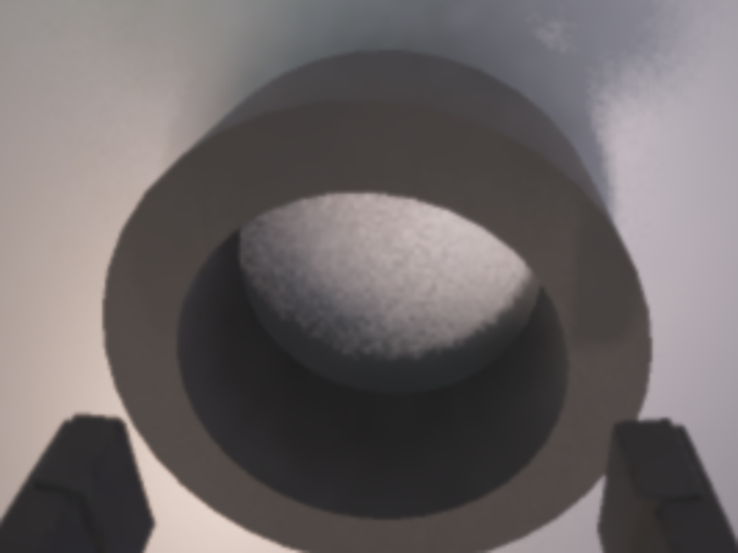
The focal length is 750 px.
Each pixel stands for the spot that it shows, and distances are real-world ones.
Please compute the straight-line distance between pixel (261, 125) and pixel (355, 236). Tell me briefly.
Around 6.4 centimeters, point to point.
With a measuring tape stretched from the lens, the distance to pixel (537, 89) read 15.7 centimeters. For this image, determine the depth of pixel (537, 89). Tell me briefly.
15.7 centimeters.
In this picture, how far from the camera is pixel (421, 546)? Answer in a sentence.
The depth is 15.9 centimeters.
